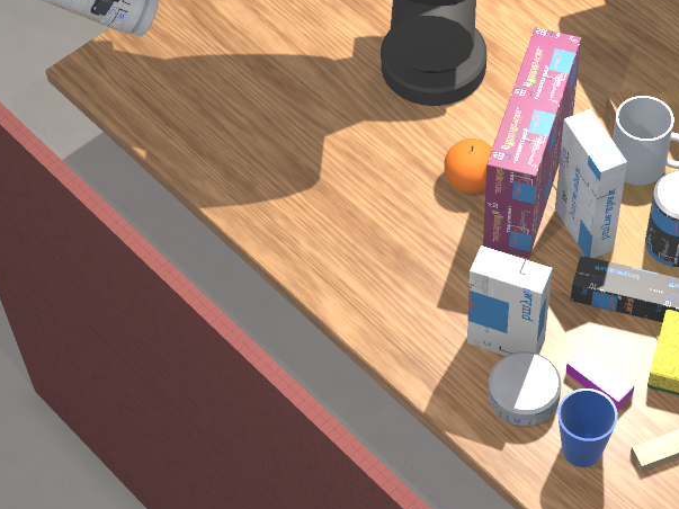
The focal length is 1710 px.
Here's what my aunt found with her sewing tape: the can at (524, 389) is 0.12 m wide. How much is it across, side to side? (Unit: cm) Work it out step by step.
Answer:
Actual size ≈ 12.0 cm (from the question)
So the width is 12.0 cm.
